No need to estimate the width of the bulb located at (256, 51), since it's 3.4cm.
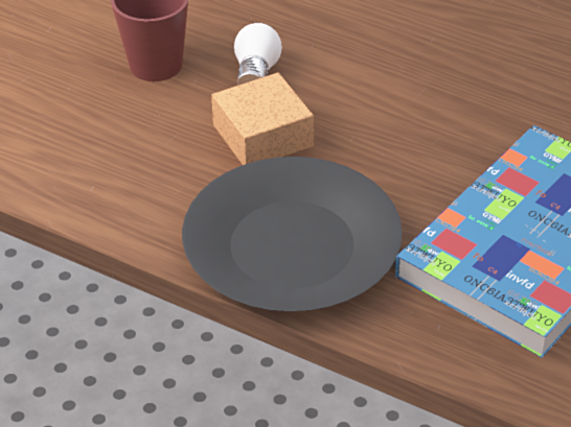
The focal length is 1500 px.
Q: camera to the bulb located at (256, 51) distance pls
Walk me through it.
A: Physical size = 3.4 cm (from the question)
Edges: (236, 55), (281, 51)
Apparent size = sqrt((281 - 236)^2 + (55 - 51)^2) = 45 px
Depth = focal length * physical size / apparent size = 1500 * 3.4 / 45 = 113.3 cm
